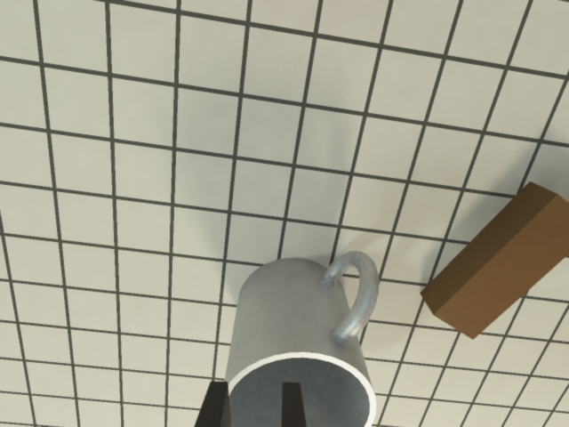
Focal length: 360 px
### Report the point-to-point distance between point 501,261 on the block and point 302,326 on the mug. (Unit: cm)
approx. 13.4 cm

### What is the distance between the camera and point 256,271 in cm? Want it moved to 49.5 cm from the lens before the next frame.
approx. 24.5 cm

